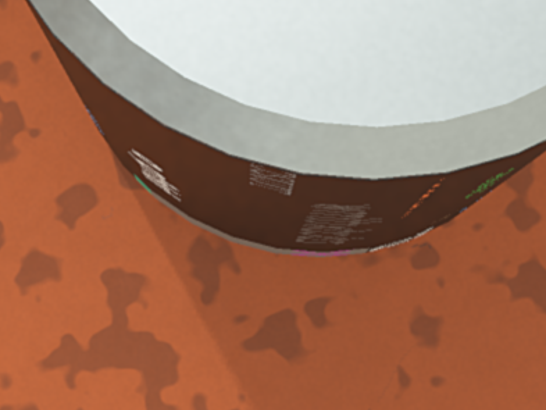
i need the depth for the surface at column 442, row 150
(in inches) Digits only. 6.1
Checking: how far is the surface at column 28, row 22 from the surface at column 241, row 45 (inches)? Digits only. 4.6
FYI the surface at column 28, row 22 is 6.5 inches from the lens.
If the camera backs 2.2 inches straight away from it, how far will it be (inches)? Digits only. 8.7
